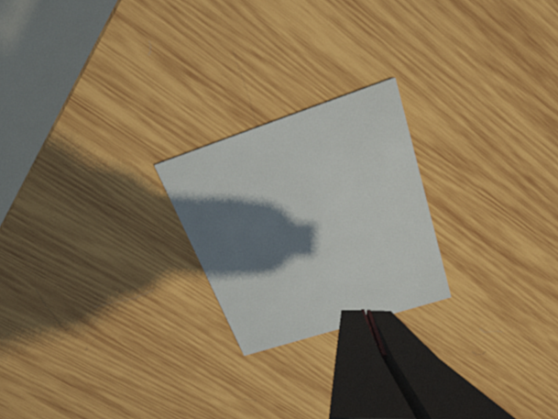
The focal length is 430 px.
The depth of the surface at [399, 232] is 7.5 inches.
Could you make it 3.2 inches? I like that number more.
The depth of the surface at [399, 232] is 7.5 inches.
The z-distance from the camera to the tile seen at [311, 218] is 7.4 inches.
